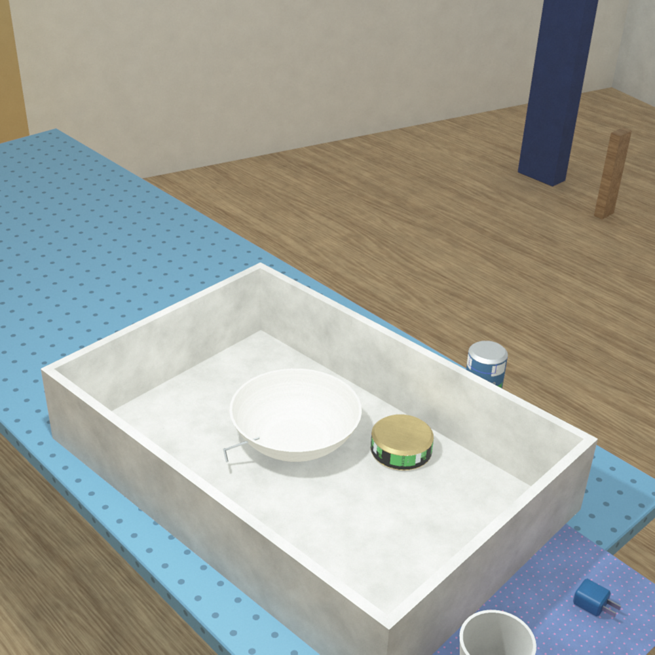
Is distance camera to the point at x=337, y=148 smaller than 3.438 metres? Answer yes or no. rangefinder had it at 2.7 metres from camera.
yes
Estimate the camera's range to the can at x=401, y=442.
approx. 0.945 metres
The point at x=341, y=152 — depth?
approx. 2.678 metres
